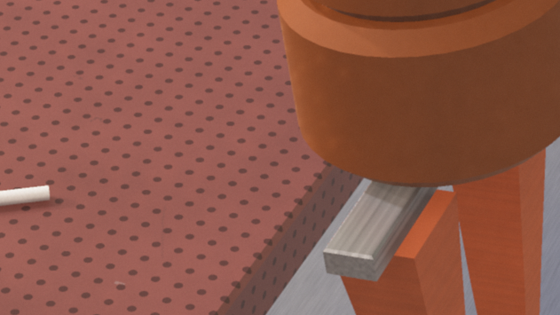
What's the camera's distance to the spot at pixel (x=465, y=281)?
190.4 cm.
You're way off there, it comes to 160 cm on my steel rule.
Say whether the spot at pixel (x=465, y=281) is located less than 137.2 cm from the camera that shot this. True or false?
False.
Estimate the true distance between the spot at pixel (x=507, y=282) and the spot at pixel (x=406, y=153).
6.7 cm.
